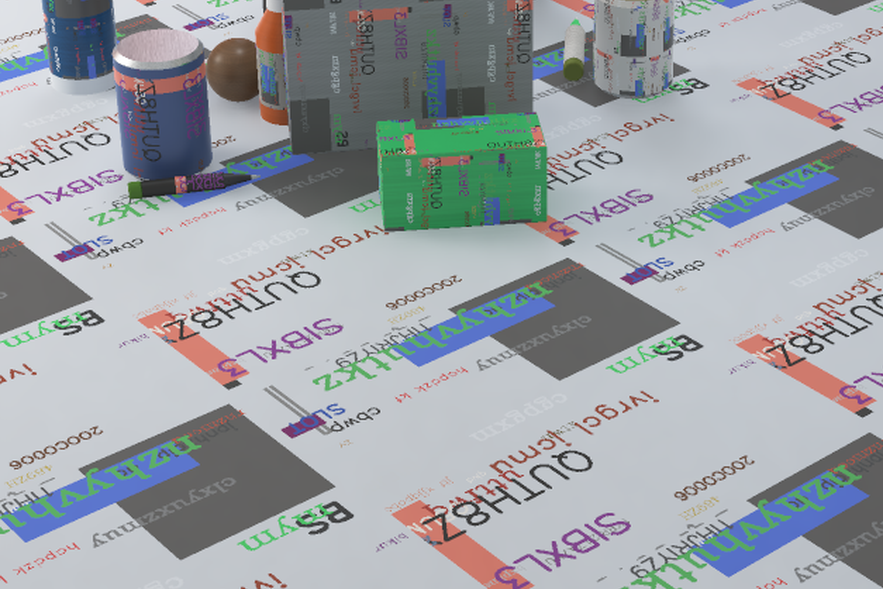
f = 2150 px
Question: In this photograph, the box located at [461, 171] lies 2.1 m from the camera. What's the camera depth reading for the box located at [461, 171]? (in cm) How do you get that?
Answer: Depth ≈ 210.0 cm (your figure)
There's nothing to calculate: the depth is 210.0 cm.
